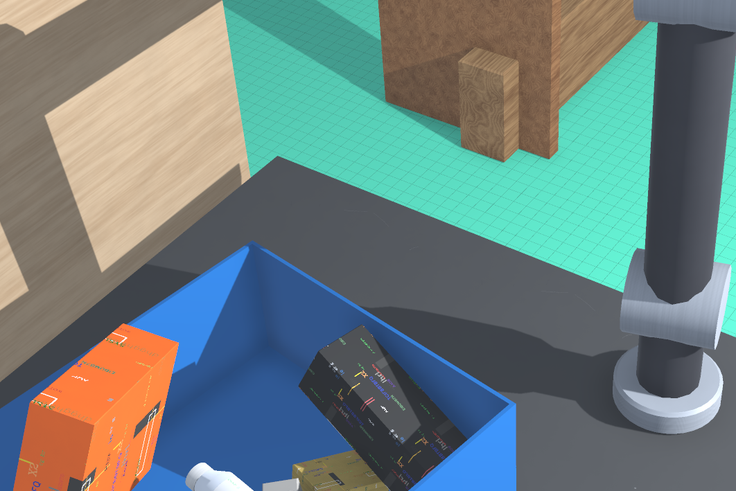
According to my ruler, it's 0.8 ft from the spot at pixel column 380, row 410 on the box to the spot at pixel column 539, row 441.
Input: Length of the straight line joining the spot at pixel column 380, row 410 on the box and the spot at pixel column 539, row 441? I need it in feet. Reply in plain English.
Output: It comes to 0.8 ft.
